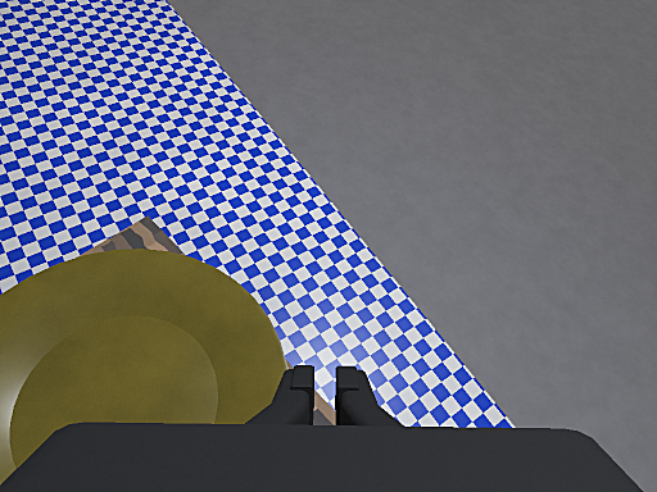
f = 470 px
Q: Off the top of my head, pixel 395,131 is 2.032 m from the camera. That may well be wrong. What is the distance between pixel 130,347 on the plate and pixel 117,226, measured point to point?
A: The distance is about 0.103 m.
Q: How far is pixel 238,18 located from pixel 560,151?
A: It's about 1.425 m.
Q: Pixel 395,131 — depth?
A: Looks like 1.753 m.
